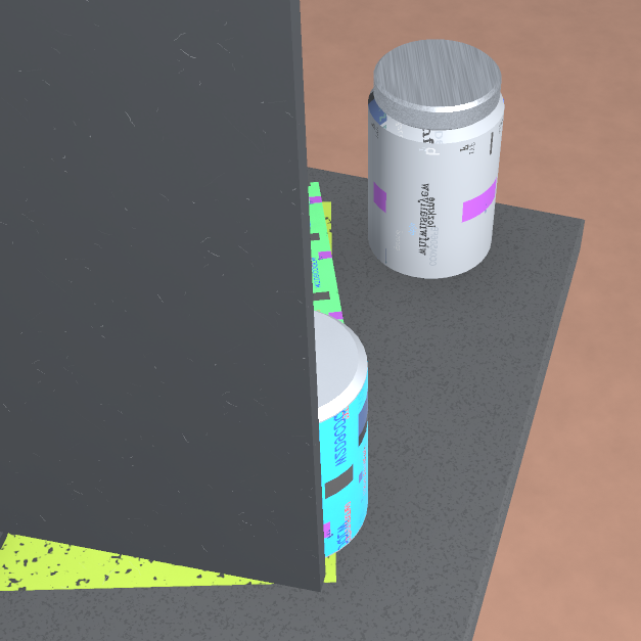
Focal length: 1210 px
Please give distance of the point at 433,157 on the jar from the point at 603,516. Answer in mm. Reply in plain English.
Roughly 865 millimeters.

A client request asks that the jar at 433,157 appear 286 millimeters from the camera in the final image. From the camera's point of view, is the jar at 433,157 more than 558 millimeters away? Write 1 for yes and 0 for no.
1

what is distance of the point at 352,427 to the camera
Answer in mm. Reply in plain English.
Roughly 534 millimeters.

